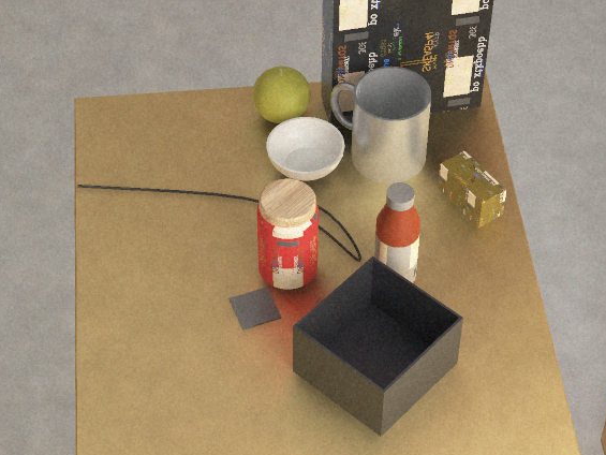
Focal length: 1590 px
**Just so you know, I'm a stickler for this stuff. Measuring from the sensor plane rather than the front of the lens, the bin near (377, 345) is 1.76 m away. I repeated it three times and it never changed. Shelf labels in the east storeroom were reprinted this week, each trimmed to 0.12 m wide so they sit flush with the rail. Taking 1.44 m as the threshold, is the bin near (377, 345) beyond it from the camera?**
Yes

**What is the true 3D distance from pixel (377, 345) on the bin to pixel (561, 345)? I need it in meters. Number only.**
1.21

